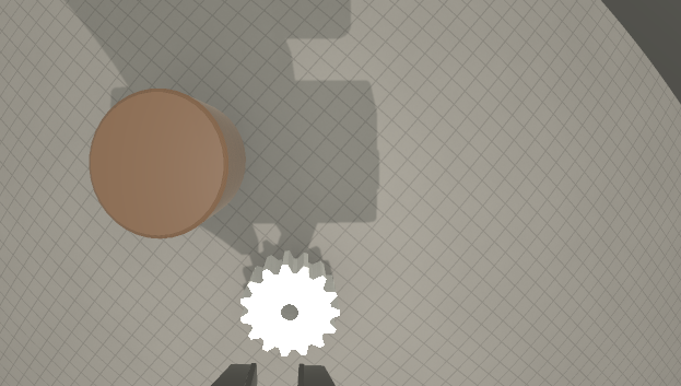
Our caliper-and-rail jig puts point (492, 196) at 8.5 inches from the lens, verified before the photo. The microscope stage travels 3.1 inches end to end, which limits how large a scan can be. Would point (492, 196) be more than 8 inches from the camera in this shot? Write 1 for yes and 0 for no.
1

